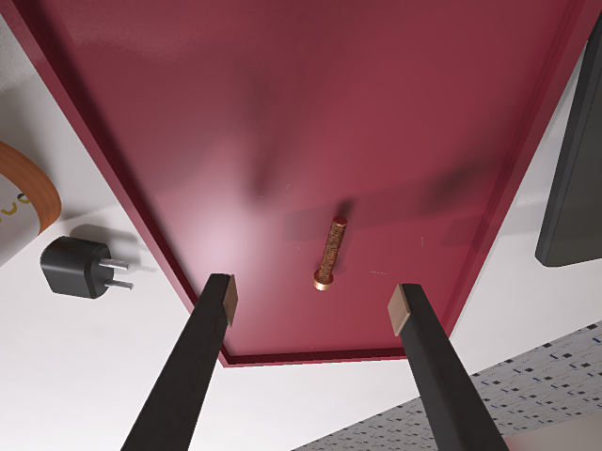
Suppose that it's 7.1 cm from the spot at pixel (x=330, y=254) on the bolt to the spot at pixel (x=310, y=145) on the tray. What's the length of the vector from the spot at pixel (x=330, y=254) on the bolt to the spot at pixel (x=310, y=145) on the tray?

7.1 cm

